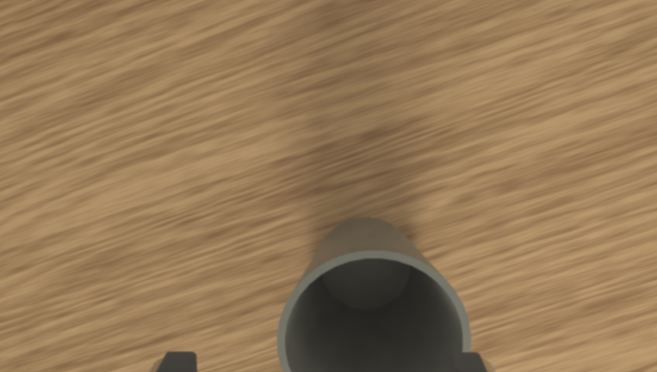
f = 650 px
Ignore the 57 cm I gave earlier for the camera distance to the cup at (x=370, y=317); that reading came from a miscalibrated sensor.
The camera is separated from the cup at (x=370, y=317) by 33 cm.
